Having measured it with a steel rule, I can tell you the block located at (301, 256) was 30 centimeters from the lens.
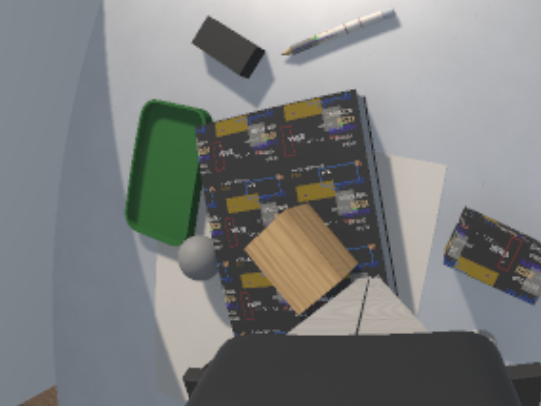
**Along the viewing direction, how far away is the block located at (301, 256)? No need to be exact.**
30 centimeters

